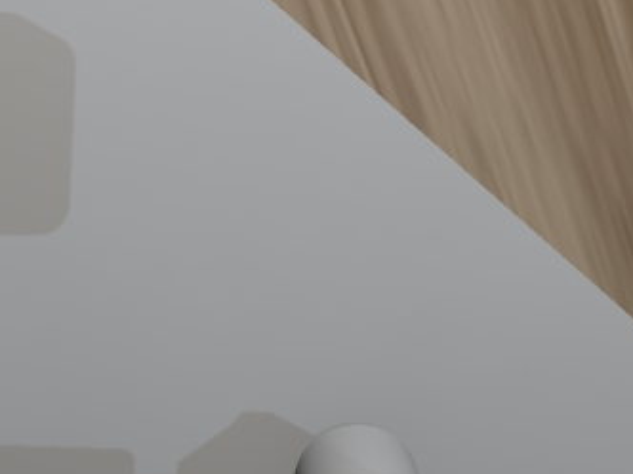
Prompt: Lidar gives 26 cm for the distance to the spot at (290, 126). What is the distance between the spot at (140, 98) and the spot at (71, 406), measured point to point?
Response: 10.3 cm

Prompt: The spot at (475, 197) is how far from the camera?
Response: 27.3 cm

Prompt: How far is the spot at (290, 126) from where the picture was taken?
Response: 26 cm

